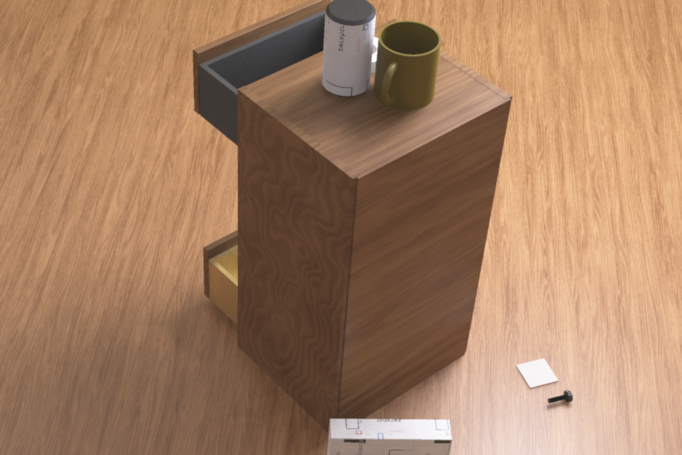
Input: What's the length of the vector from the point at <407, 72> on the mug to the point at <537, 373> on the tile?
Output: ~0.63m
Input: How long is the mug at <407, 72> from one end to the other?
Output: ~0.12m
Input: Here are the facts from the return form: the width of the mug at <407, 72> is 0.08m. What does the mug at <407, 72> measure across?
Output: 0.08m
